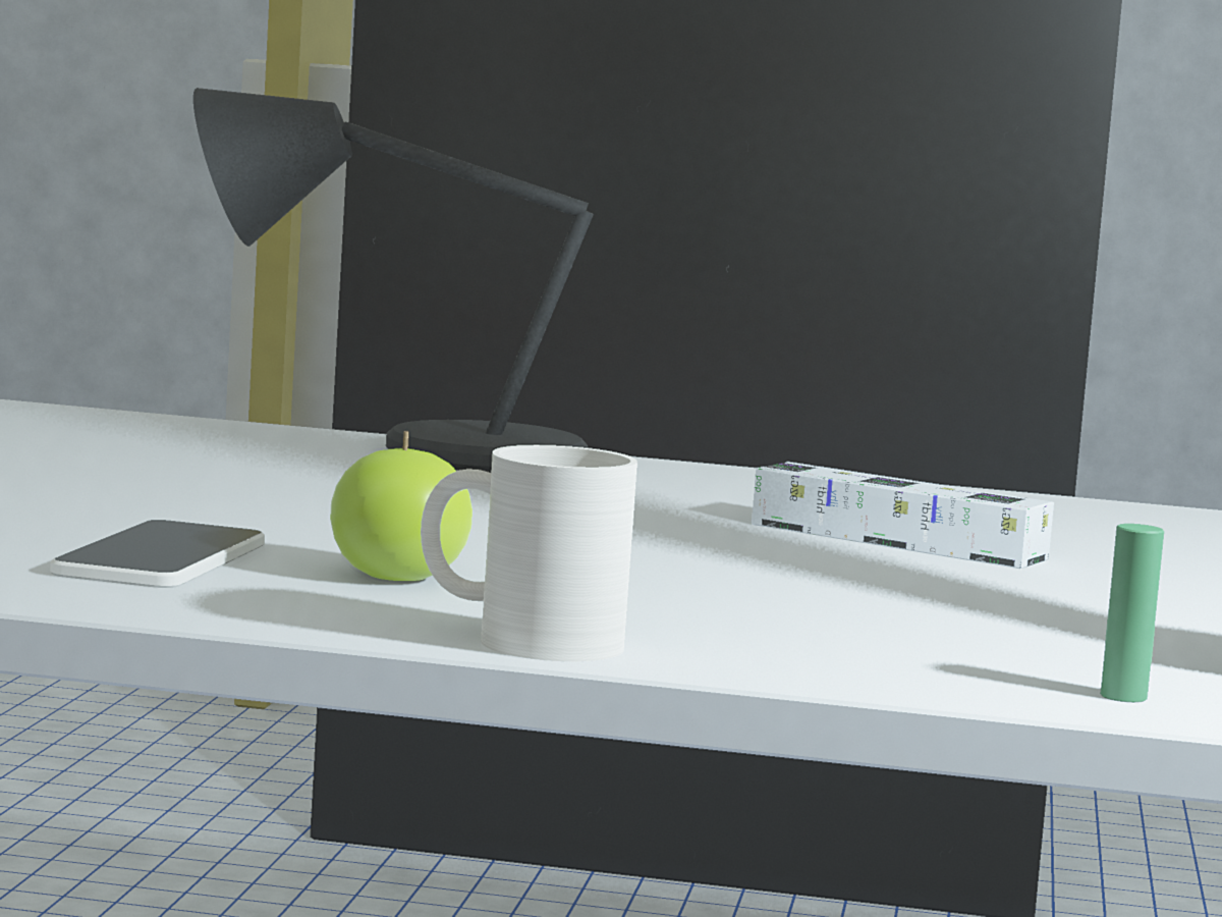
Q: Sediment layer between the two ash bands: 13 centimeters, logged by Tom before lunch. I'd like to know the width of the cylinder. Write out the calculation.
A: Distance ~ 127.6 cm
Endpoints: (1108, 610), (1155, 615)
Size in the image = sqrt((1155 - 1108)**2 + (615 - 610)**2) = 47 px
Focal length ~ 2660 px
Real size = distance * size in the image / focal length = 127.6 * 47 / 2660 = 2.3 cm
